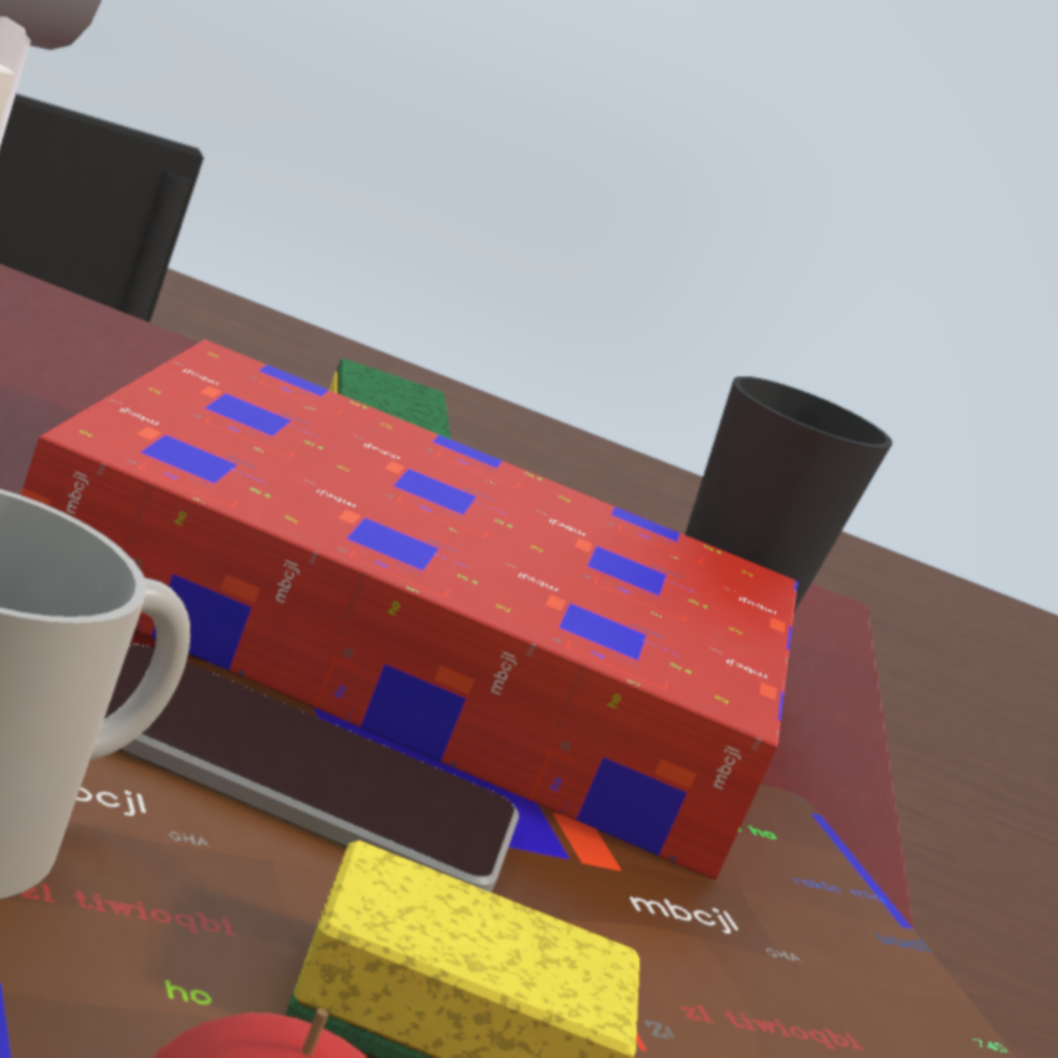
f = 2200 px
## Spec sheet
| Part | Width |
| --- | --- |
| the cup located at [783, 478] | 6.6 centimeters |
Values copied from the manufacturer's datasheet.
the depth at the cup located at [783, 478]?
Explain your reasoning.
Actual size ≈ 6.6 cm, as given
Edge pixels: (712, 447), (844, 524)
Apparent size = √((844 - 712)² + (524 - 447)²) = 153 px
Depth = focal length × actual size / apparent size = 2200 × 6.6 / 153 = 94.9 cm
